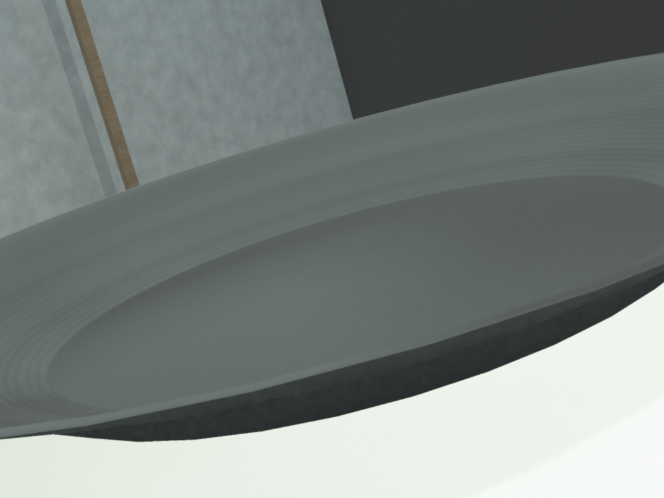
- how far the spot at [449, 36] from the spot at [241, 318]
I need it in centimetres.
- 405 cm
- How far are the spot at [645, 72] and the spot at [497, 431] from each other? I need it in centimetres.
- 16.3 cm
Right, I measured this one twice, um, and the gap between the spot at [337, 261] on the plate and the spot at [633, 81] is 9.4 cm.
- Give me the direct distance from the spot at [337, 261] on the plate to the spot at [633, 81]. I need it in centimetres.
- 9.4 cm
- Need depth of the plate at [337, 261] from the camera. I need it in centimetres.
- 25 cm
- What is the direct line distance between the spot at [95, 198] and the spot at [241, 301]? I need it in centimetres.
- 345.2 cm
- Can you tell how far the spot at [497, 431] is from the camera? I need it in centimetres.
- 15.1 cm
